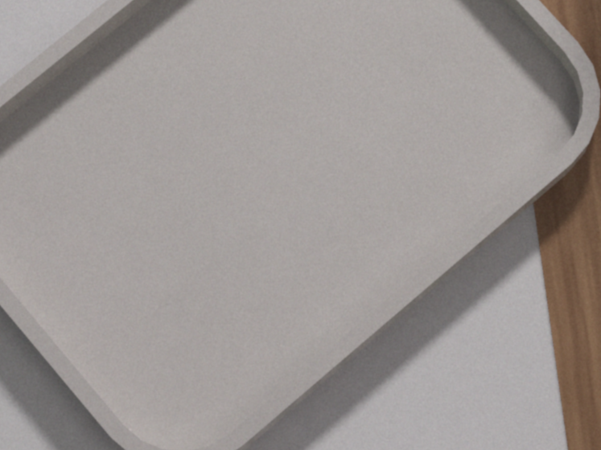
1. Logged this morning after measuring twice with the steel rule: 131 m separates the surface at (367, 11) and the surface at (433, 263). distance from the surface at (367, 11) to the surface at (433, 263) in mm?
Roughly 131 millimeters. The 131 m figure must have the wrong number or unit.
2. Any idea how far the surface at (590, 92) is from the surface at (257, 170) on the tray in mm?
roughly 161 millimeters
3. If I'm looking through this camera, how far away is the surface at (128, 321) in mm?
roughly 810 millimeters
